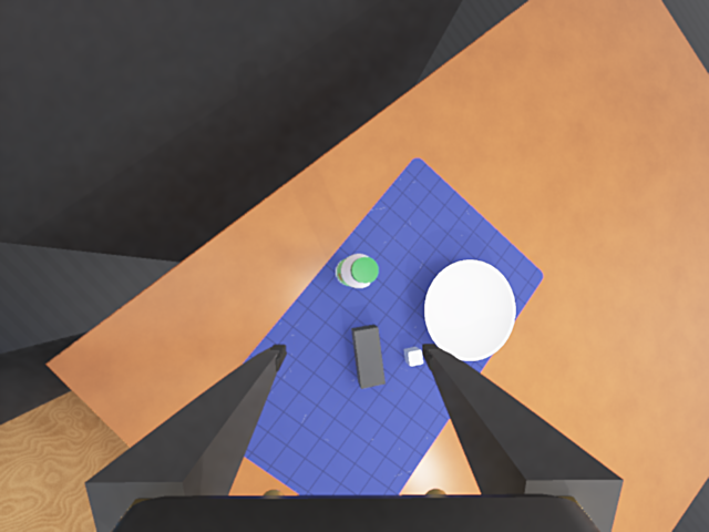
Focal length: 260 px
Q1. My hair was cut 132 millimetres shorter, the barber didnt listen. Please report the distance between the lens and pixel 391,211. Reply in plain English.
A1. It's roughly 418 millimetres from the lens.

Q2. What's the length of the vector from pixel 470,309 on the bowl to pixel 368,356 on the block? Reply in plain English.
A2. Looks like 191 millimetres.

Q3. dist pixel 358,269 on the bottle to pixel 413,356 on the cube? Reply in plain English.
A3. Approximately 193 millimetres.

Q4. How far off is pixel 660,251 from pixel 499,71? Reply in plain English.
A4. ~481 millimetres

